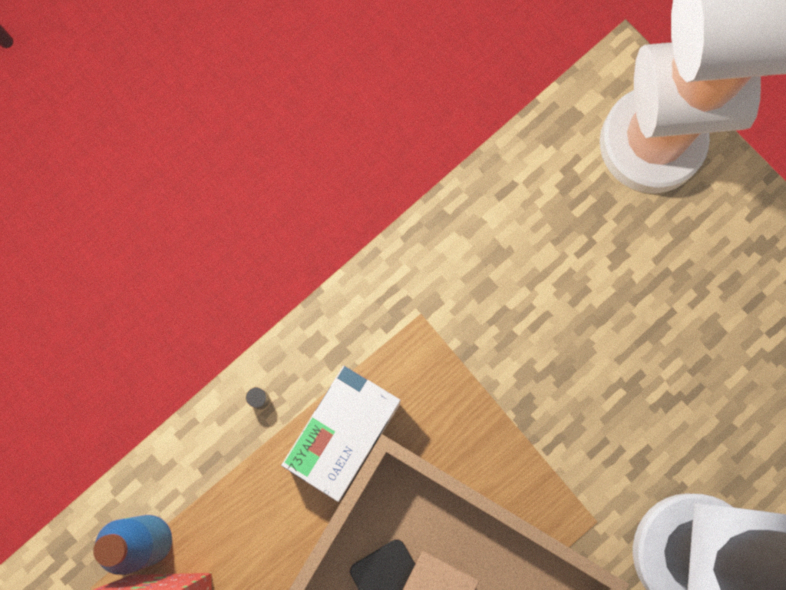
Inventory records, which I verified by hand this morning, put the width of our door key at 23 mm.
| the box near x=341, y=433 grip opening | 73 mm |
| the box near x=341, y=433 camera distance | 1129 mm |
